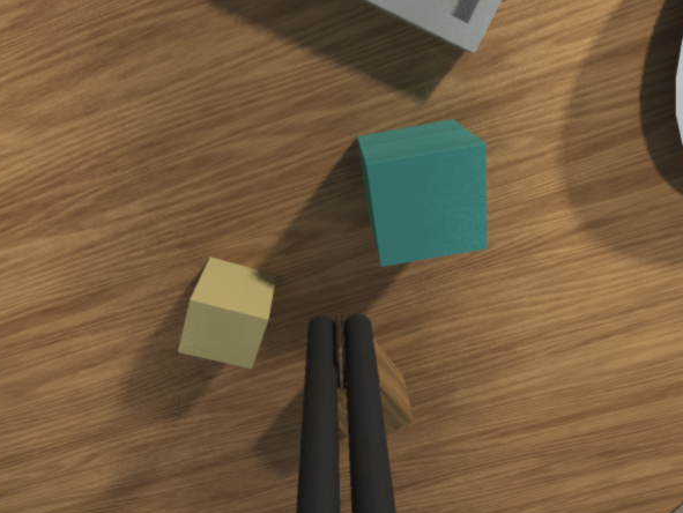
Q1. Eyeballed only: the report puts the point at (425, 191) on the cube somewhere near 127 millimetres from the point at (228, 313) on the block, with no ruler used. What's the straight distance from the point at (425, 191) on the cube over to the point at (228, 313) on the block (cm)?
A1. 9.8 centimeters

